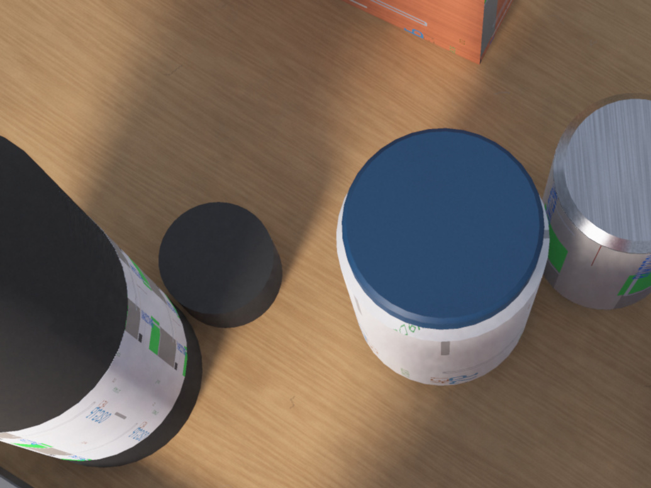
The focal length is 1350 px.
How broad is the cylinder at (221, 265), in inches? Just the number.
2.3
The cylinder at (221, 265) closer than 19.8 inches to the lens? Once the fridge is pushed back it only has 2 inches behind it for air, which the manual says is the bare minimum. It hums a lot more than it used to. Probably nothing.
No
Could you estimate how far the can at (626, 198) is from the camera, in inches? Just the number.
20.6
